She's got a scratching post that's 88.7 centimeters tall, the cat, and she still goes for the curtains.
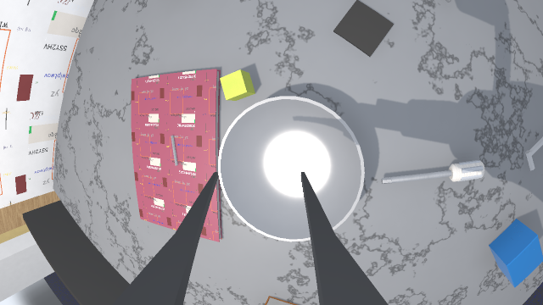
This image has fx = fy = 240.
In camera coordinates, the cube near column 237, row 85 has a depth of 24.8 centimeters.
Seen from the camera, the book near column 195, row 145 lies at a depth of 29.3 centimeters.
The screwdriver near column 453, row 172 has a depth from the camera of 20.4 centimeters.
